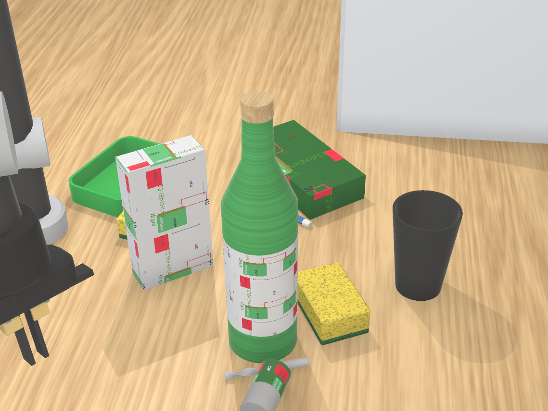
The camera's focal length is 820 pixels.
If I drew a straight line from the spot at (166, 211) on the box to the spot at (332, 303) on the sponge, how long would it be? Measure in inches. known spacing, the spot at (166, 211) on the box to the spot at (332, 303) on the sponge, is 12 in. 12
